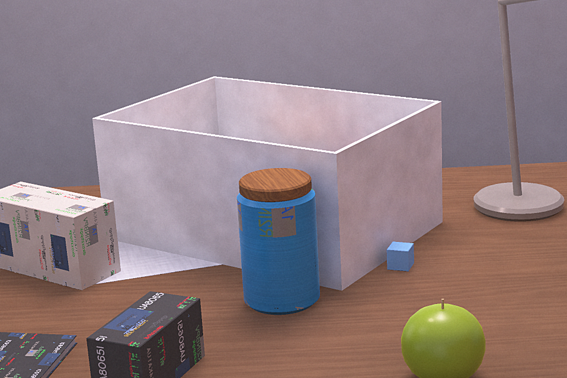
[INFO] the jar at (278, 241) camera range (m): 1.26
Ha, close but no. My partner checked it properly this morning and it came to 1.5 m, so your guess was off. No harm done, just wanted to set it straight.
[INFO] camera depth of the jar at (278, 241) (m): 1.5
